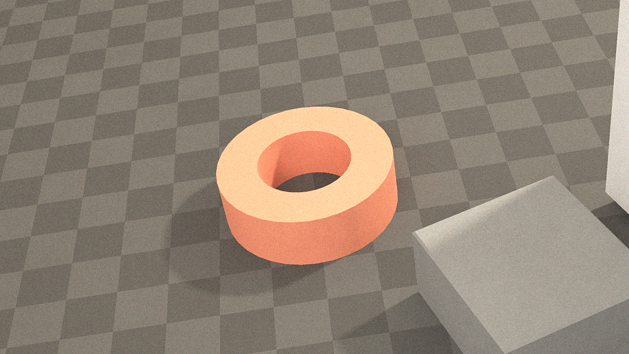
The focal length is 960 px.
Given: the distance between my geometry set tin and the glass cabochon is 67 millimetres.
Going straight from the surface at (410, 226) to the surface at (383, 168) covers 22 millimetres.
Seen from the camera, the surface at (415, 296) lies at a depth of 296 millimetres.
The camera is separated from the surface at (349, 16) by 424 millimetres.
